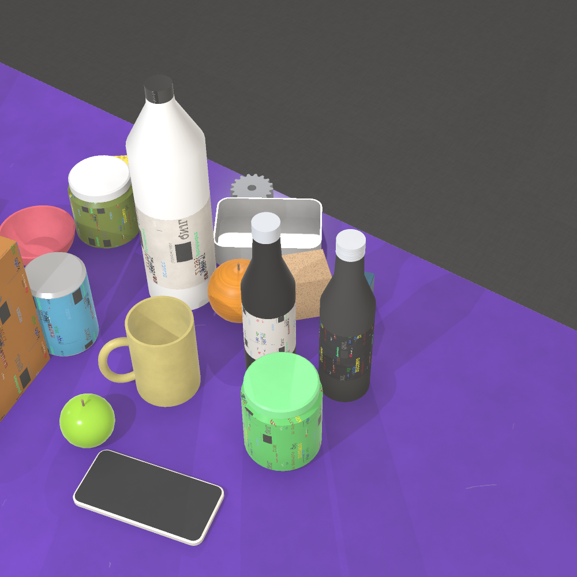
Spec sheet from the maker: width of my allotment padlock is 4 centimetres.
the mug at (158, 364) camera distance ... 111 centimetres
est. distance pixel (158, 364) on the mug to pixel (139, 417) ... 8 centimetres
